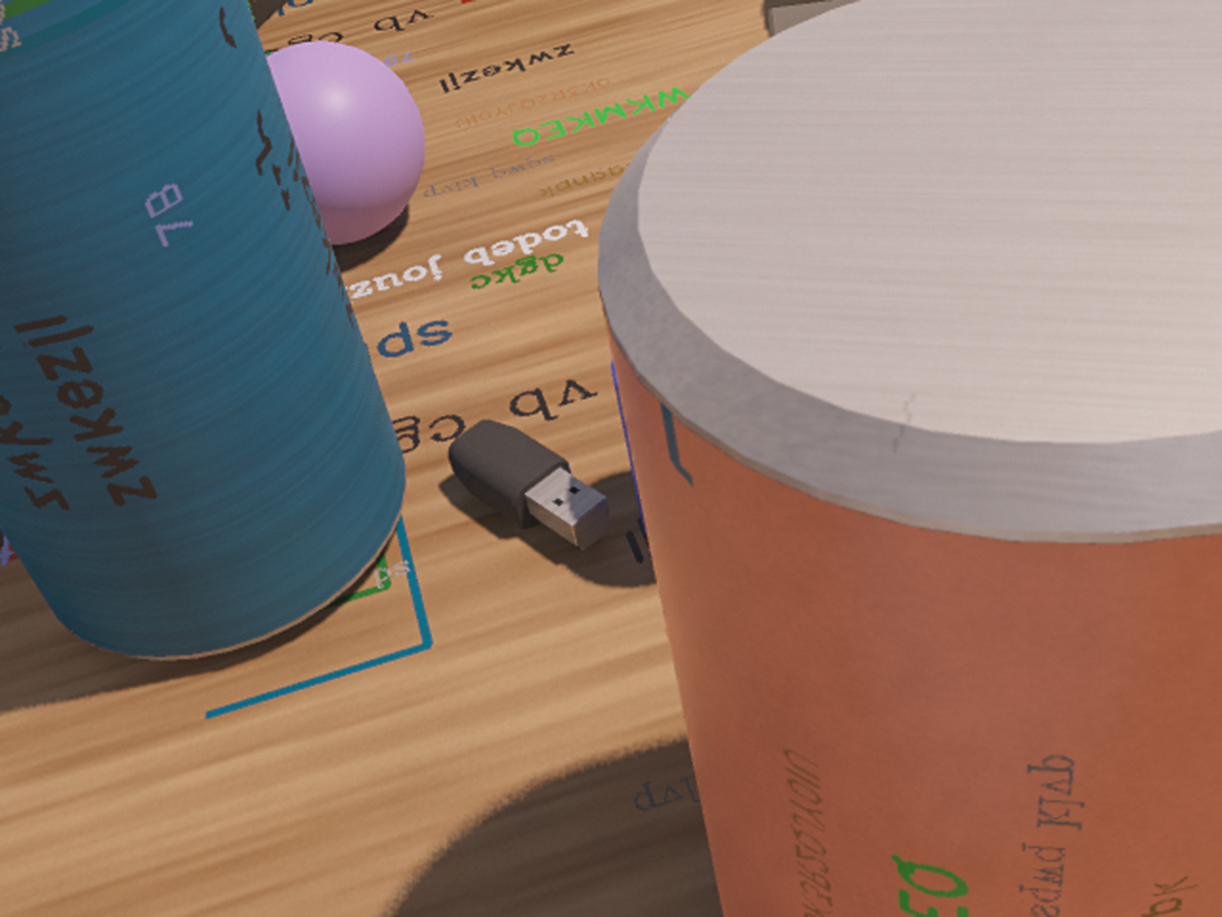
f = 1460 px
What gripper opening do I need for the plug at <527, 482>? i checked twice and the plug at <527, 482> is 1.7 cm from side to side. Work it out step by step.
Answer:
Real size ≈ 1.7 cm (given)
No estimate is needed, so the answer is 1.7 cm.
